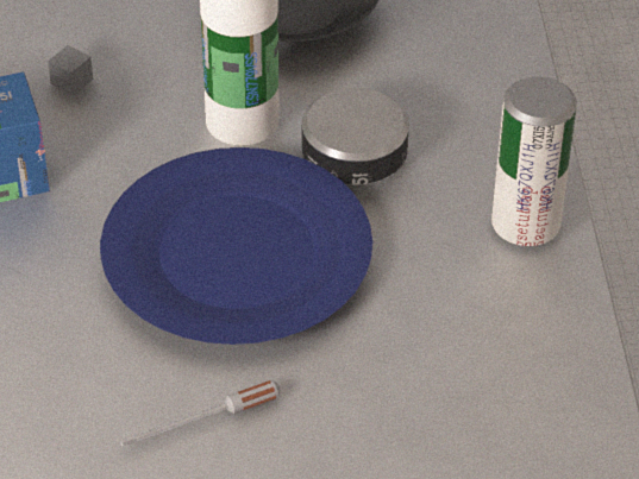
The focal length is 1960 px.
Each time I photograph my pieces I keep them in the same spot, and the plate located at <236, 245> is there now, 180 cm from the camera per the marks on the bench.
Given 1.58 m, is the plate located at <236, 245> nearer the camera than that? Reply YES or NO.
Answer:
NO
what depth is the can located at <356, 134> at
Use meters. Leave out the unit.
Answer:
1.85
